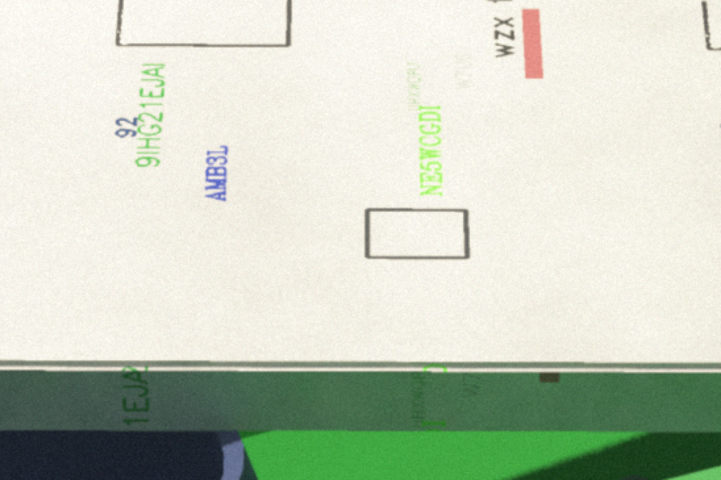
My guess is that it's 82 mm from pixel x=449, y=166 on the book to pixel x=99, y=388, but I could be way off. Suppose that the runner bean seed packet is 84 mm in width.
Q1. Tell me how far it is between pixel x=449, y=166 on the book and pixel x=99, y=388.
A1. approximately 70 mm

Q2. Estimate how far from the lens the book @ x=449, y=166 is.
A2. approximately 663 mm

